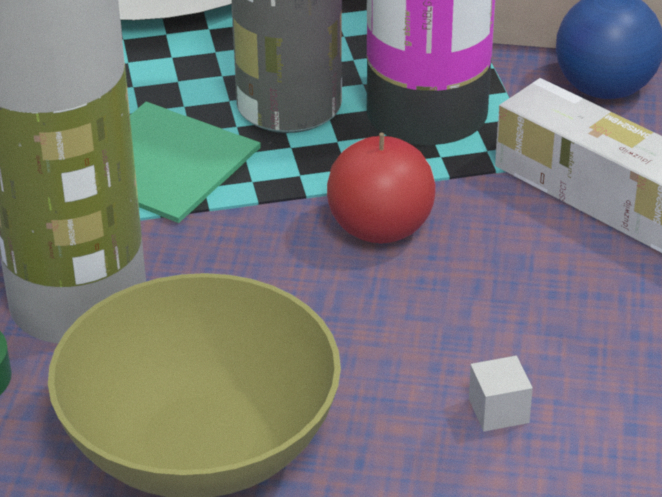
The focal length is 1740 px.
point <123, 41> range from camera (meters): 1.155
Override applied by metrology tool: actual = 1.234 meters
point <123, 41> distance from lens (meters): 1.234
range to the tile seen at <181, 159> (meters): 1.117
